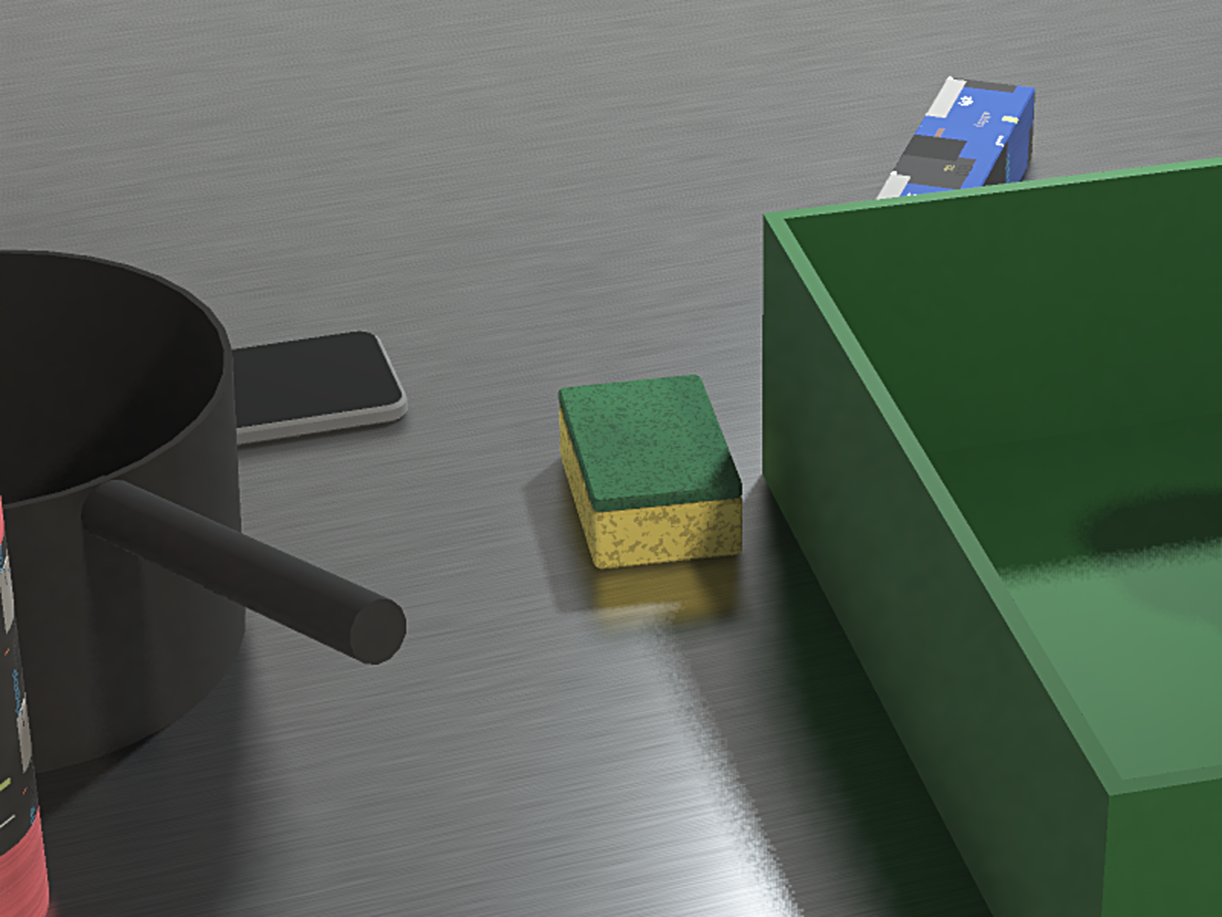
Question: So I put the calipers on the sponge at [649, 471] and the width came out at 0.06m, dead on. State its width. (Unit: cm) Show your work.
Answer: Actual size ≈ 6.0 cm, as given
So the width is 6.0 cm.
